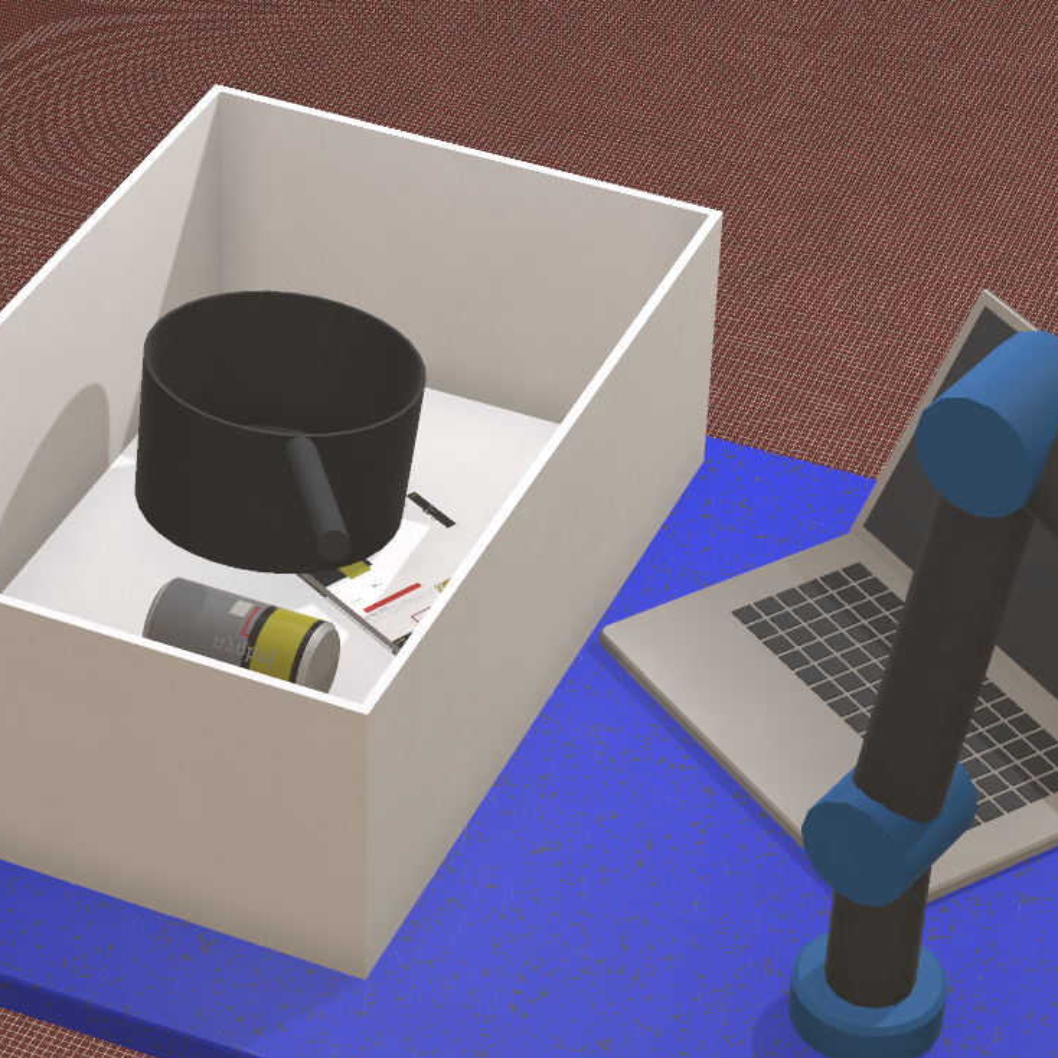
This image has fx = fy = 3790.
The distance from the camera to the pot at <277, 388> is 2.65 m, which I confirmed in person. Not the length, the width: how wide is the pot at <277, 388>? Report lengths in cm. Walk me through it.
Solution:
Distance from the camera = 265.0 cm (from the question)
Opposite edges: (139, 418), (413, 446)
Apparent span = √((413 − 139)² + (446 − 418)²) = 275 px
True span = distance from the camera × apparent span / focal length = 265.0 × 275 / 3790 = 19.2 cm
